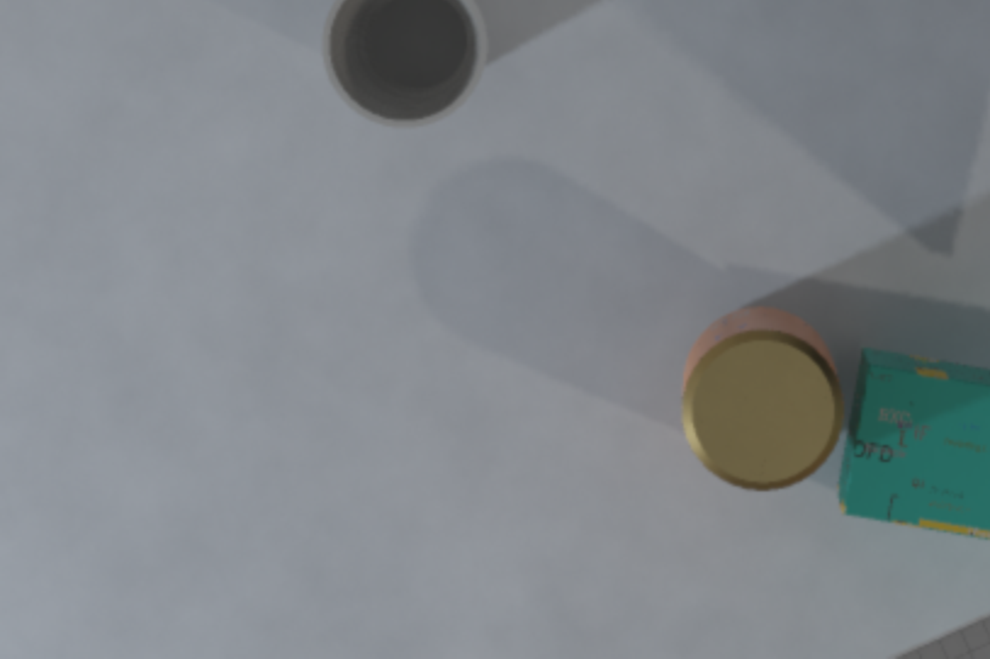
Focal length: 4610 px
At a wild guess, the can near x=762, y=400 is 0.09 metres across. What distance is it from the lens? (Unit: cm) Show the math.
Physical span ≈ 6.5 cm
Opposite edges: (682, 398), (842, 398)
Apparent span = 842 − 682 = 160 px
Depth = focal length × physical span / apparent span = 4610 × 6.5 / 160 = 187.3 cm
